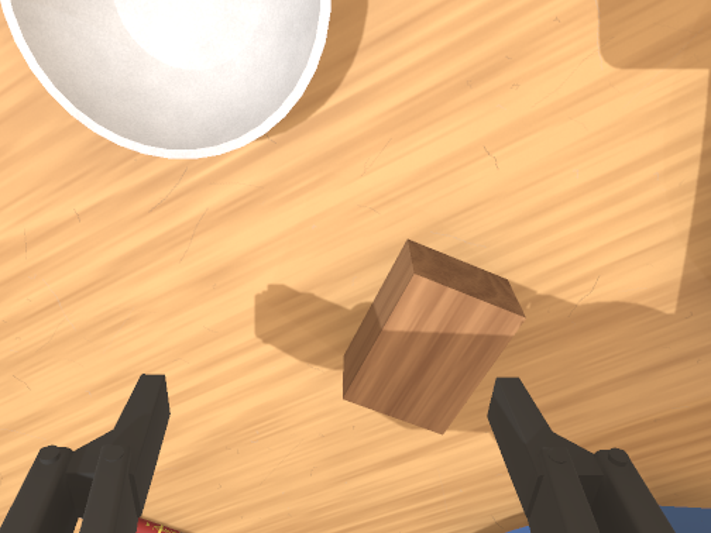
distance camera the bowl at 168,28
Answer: Relative to the camera, the bowl at 168,28 sits at a depth of 18.8 cm.
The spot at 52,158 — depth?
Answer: The spot at 52,158 has a depth from the camera of 21.2 cm.
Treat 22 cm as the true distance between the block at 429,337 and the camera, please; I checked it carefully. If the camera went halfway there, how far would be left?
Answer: That comes to 11 cm.
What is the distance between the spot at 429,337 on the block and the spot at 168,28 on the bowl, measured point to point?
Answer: Measured point to point, the spot at 429,337 on the block and the spot at 168,28 on the bowl are 14.4 cm apart.
